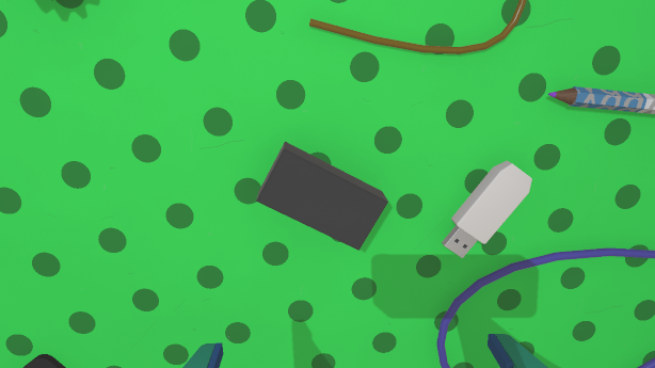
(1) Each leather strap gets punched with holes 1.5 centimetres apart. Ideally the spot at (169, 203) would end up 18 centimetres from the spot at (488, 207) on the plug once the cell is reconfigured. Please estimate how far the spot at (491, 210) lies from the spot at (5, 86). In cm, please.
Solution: about 22.3 centimetres
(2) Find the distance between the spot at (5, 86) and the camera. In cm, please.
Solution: about 18.6 centimetres
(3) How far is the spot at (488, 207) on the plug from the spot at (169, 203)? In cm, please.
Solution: about 15 centimetres
